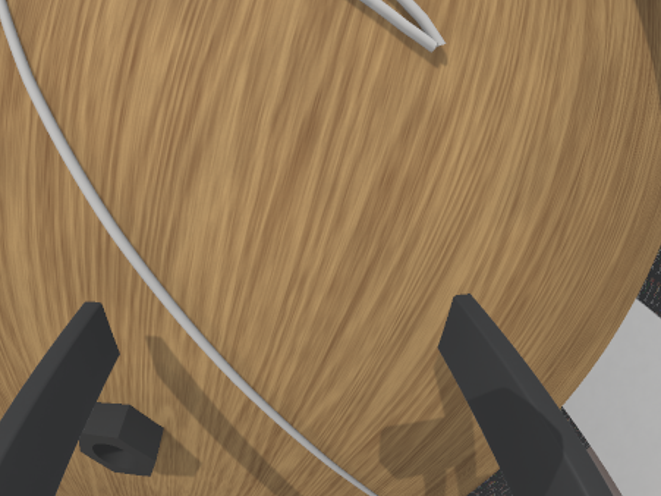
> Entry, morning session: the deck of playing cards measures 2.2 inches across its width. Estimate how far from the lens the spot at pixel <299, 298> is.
4.3 inches from the camera.
